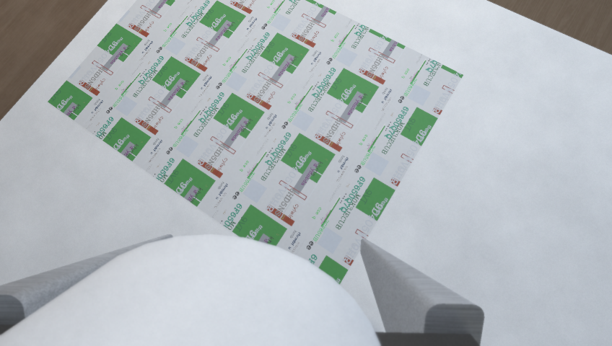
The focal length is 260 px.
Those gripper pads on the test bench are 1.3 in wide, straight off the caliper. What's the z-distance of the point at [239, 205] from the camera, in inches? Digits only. 8.1
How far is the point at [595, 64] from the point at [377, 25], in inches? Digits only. 7
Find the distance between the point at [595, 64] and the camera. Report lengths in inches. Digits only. 8.4
